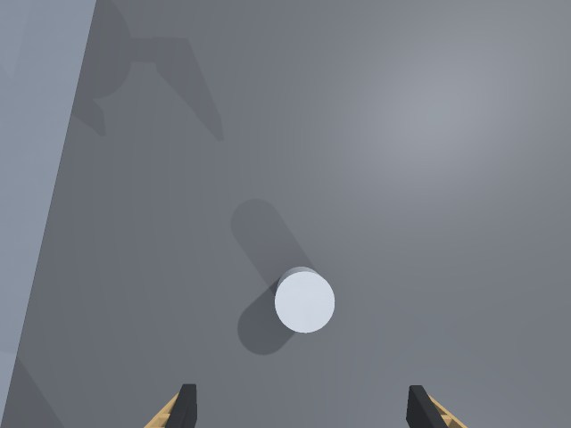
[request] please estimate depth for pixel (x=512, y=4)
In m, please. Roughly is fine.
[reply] 0.34 m.
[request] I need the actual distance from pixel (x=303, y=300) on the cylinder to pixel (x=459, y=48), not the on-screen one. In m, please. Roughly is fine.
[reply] 0.31 m.
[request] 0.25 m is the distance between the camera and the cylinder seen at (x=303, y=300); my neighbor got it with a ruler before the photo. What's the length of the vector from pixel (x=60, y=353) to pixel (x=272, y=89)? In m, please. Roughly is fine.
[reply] 0.34 m.
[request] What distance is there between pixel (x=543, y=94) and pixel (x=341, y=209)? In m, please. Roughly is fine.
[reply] 0.25 m.
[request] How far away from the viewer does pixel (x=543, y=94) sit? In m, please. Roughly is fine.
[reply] 0.33 m.
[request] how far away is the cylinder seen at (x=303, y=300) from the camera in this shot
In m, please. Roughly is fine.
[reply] 0.25 m.
